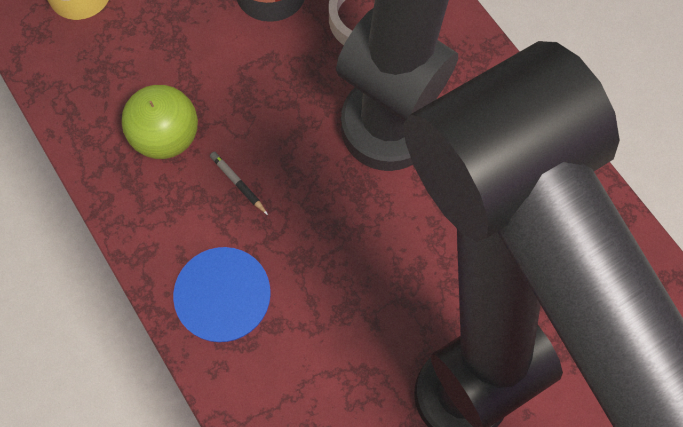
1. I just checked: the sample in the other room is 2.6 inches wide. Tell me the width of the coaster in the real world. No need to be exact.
4 inches
